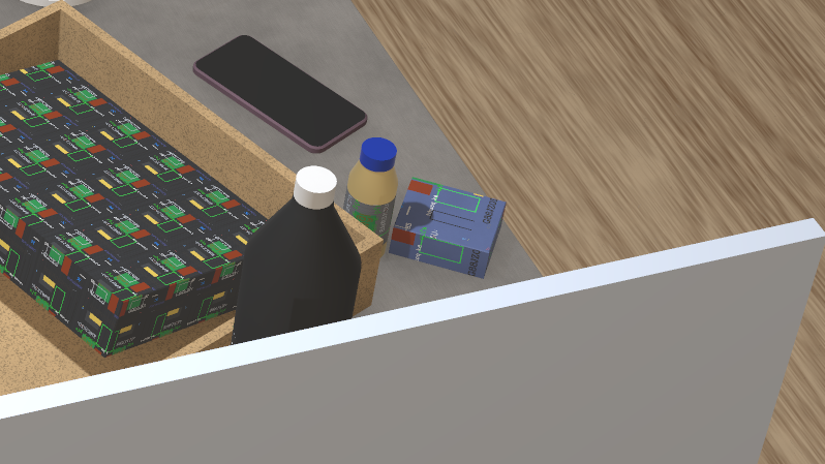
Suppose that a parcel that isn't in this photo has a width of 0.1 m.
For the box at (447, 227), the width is 0.09 m.
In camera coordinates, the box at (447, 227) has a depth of 2.74 m.
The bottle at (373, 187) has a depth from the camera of 2.69 m.
